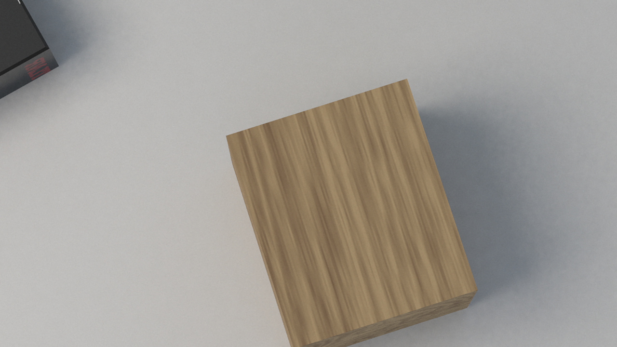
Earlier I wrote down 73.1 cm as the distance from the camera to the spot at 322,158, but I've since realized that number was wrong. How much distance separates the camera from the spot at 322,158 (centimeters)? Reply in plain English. The distance between the lens and the spot at 322,158 is 62 cm.
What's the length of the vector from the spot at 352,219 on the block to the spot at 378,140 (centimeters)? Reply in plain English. The direct distance between the spot at 352,219 on the block and the spot at 378,140 works out to 2.2 cm.
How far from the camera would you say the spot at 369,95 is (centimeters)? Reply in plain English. The spot at 369,95 has a depth from the camera of 62.2 cm.
